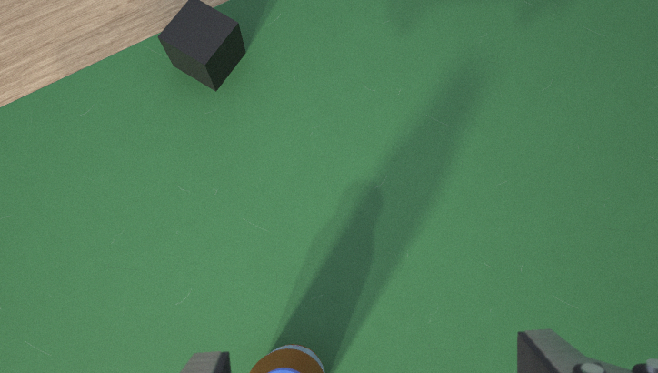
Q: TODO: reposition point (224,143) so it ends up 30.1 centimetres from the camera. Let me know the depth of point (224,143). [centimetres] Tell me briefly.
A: The depth at point (224,143) is 38.4 cm.
